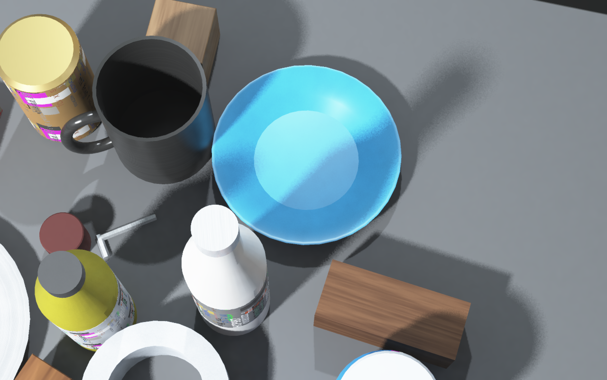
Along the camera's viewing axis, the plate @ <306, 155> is 36 inches out.
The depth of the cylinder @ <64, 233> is 34 inches.
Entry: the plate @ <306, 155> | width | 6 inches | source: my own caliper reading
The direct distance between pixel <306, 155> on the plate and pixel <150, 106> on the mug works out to 5 inches.
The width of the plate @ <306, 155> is 6 inches.
